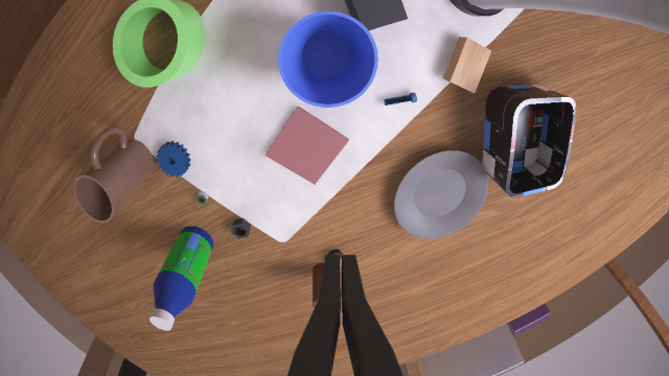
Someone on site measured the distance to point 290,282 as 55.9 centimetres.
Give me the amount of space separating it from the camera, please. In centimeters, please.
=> 55.9
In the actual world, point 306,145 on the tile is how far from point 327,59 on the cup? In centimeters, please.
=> 12.6
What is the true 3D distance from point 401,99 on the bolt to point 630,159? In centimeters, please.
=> 68.3
